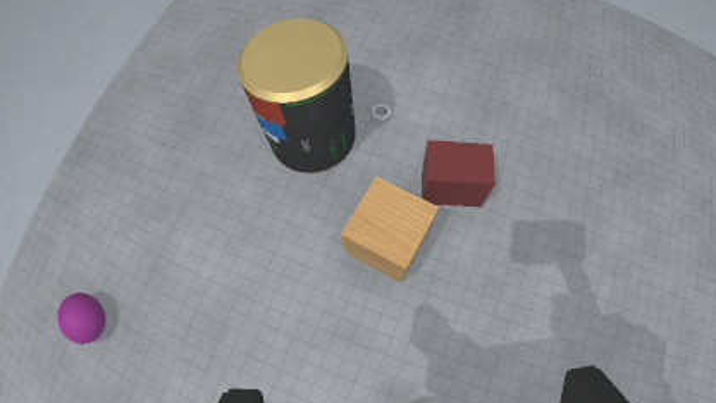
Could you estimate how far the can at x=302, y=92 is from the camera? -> About 9.9 in
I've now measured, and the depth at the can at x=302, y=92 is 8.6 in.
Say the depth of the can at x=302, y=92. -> 8.6 in
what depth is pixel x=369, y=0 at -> About 14.6 in
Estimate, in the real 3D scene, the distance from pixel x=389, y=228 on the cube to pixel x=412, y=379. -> About 3.9 in
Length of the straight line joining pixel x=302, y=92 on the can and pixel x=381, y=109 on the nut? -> About 4.4 in
